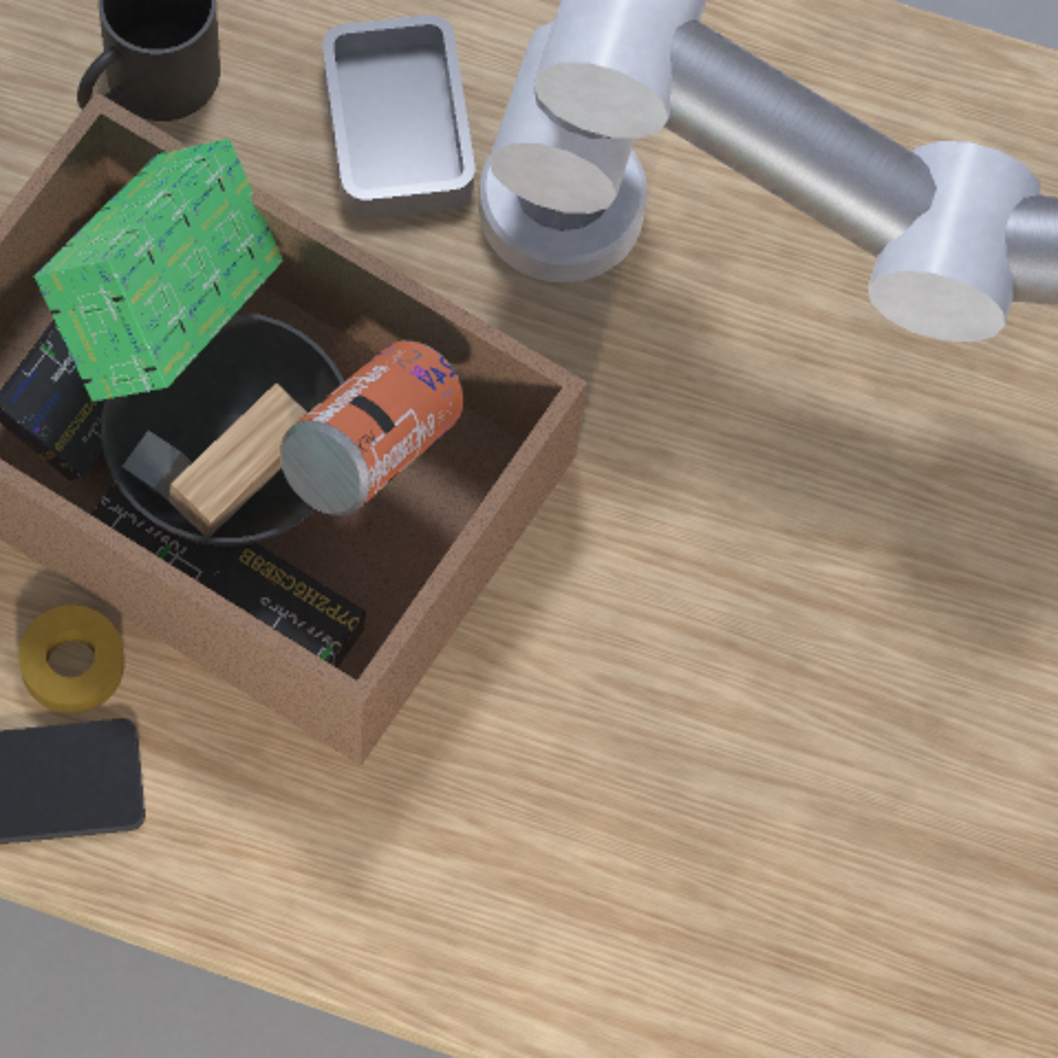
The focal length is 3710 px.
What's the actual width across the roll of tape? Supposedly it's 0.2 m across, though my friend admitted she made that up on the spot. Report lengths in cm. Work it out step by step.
Distance ≈ 240.0 cm
Edge pixels: (18, 660), (122, 660)
Span in the image = 122 - 18 = 104 px
Real span = distance × span in the image / focal length = 240.0 × 104 / 3710 = 6.7 cm
